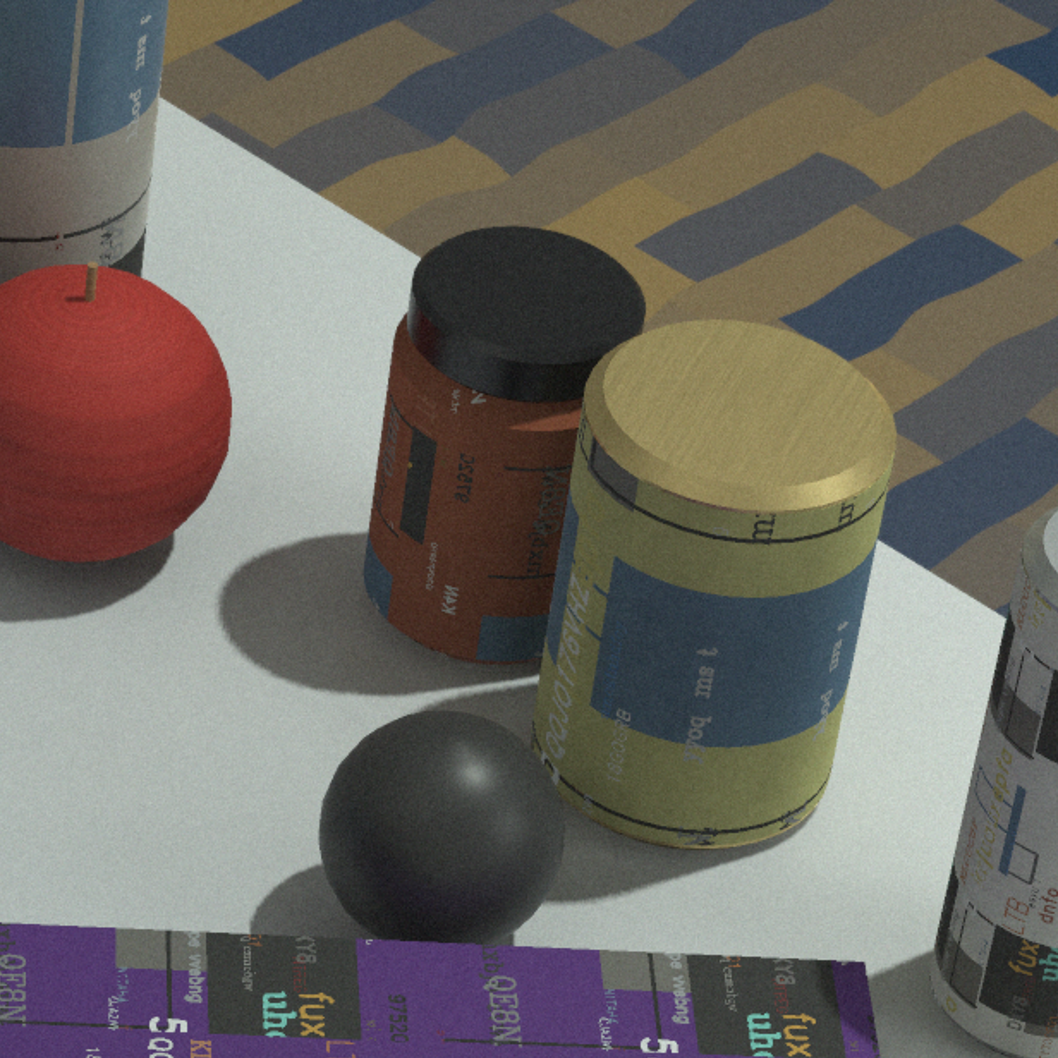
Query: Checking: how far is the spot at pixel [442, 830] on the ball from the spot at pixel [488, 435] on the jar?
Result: 0.12 m.
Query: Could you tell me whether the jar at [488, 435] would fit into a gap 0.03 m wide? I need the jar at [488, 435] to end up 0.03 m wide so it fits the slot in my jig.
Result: No.
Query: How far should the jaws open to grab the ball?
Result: 0.06 m.
